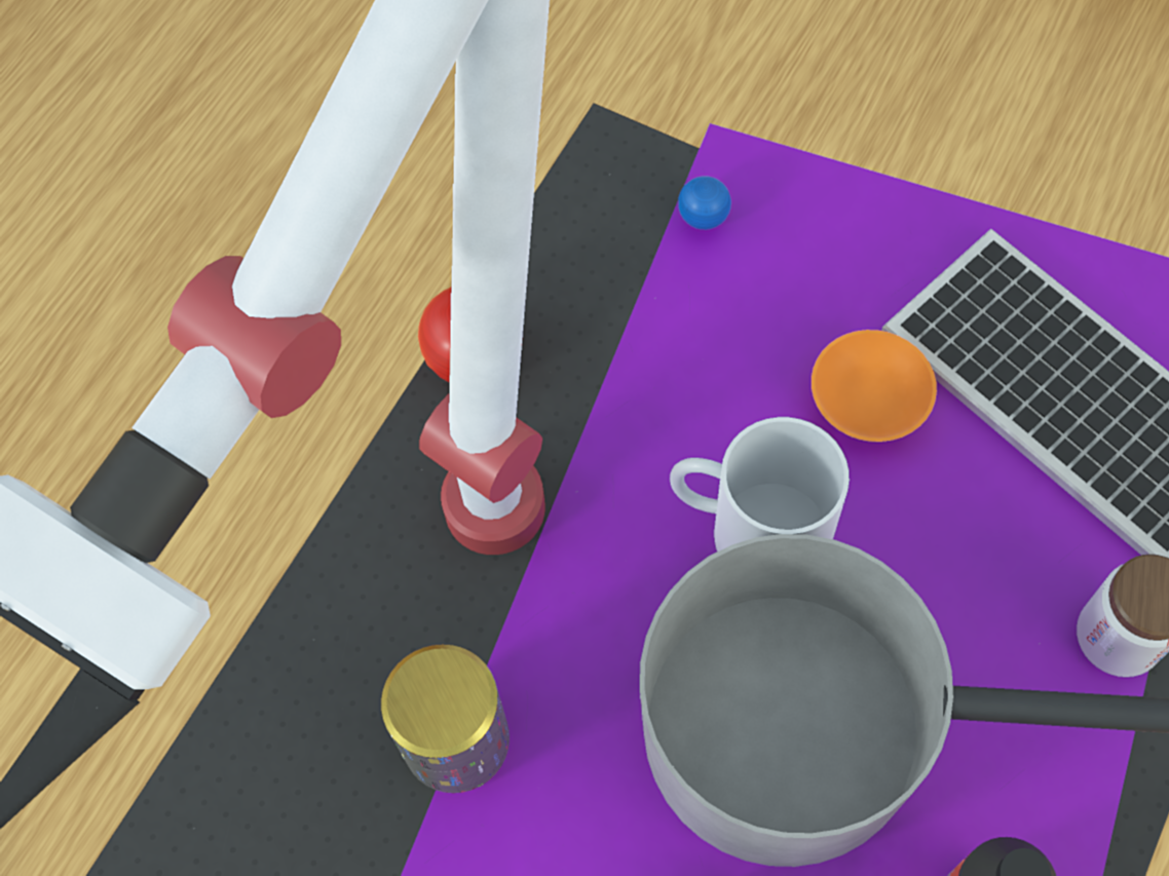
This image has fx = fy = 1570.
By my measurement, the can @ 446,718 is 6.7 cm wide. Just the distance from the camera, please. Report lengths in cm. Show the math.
Actual size ≈ 6.7 cm (your figure)
Edge pixels: (396, 744), (497, 693)
Apparent size = sqrt((497 - 396)^2 + (744 - 693)^2) = 113 px
Depth = focal length * actual size / apparent size = 1570 * 6.7 / 113 = 93.1 cm
